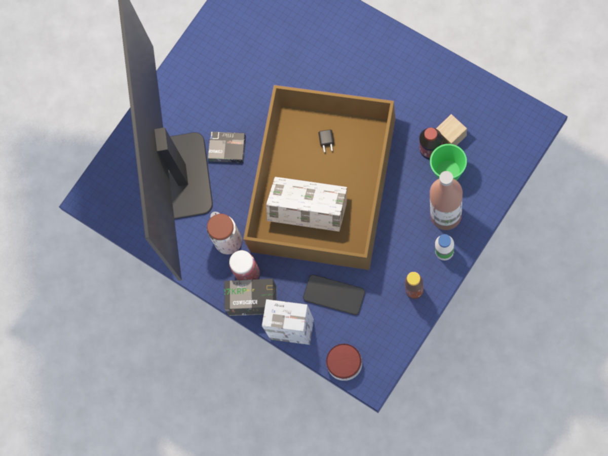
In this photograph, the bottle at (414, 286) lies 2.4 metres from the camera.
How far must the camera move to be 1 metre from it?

Going by the figure you gave, it's 1.4 metres.

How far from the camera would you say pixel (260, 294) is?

The camera is 2.45 metres from pixel (260, 294).

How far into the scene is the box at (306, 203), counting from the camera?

It's 2.48 metres away.

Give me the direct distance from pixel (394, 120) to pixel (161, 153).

0.46 metres

